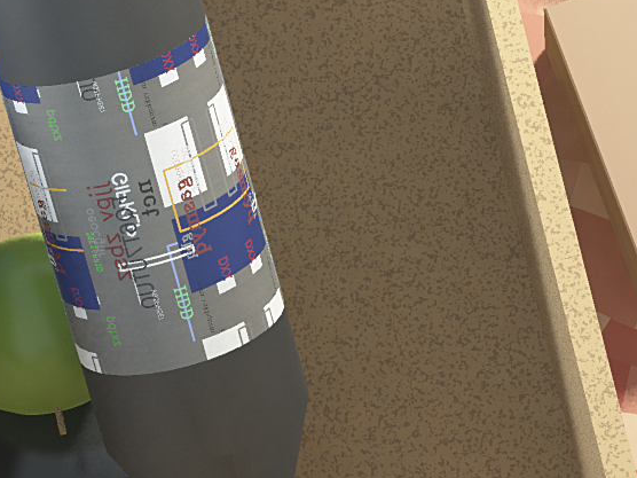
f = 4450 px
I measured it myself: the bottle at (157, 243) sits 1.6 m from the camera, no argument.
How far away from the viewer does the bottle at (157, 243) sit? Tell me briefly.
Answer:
It's 1.6 m away.
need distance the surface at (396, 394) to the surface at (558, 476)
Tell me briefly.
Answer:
It comes to 0.07 m.
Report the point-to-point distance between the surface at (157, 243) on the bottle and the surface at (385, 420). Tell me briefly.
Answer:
I get 0.18 m.
